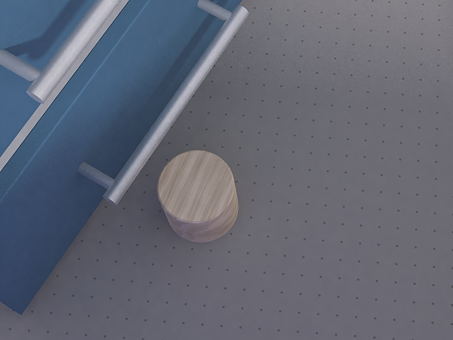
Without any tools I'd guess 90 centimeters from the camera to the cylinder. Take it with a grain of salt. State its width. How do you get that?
Distance ≈ 64.8 cm
Edge pixels: (164, 211), (233, 181)
Span in the image = √((233 - 164)² + (211 - 181)²) = 75 px
Focal length ≈ 920 px
True span = distance · span in the image / focal length = 64.8 · 75 / 920 = 5.3 cm
